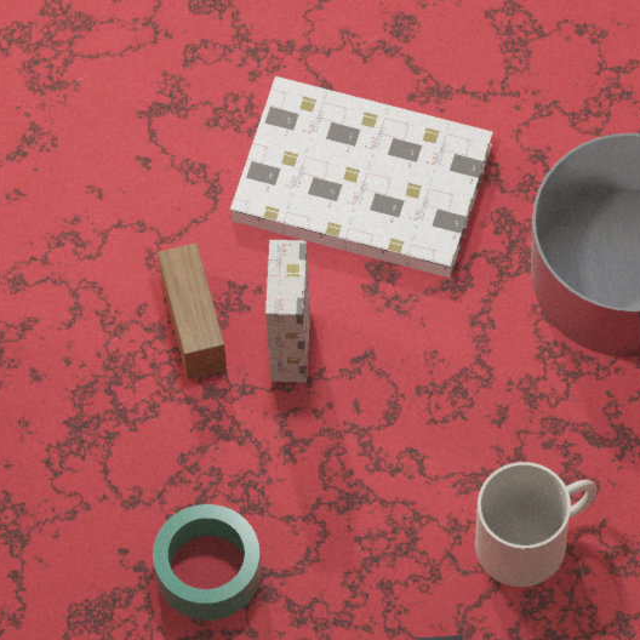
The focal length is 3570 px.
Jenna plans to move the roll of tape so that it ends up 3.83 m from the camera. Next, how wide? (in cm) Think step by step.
Distance ≈ 351.3 cm
Opposite edges: (155, 570), (259, 553)
Span in the image = √((259 - 155)² + (570 - 553)²) = 105 px
True span = distance · span in the image / focal length = 351.3 · 105 / 3570 = 10.3 cm
